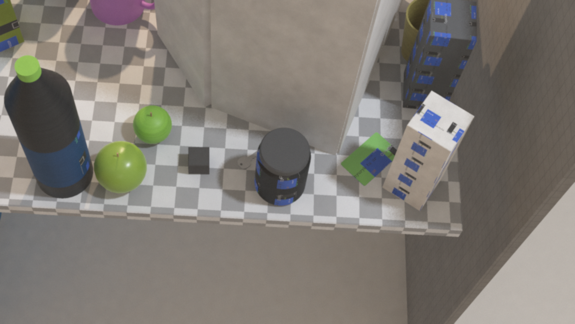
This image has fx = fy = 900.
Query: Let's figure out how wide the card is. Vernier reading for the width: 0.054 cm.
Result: About 0.054 meters, going by the photo. Is 0.054 cm a typo?
